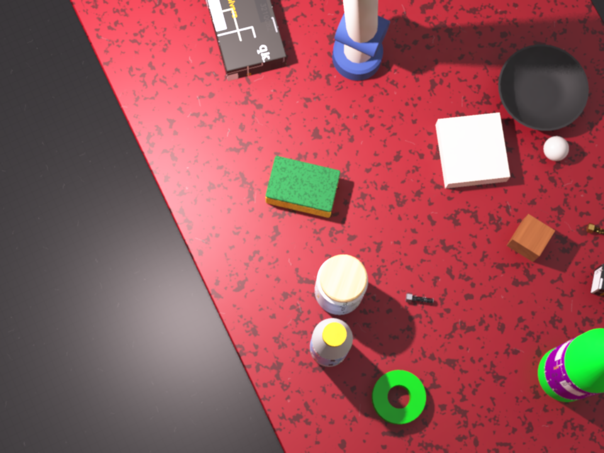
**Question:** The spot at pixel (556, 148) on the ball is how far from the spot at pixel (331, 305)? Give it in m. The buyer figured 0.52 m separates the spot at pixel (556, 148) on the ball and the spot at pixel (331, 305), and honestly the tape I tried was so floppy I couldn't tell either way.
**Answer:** ~0.39 m

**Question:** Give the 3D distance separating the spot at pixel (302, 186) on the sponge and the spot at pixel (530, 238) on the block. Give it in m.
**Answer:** ~0.32 m

